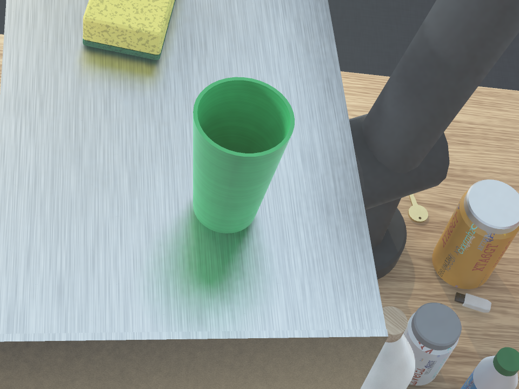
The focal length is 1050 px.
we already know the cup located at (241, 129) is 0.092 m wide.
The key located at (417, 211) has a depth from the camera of 2.007 m.
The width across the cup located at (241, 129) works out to 0.092 m.
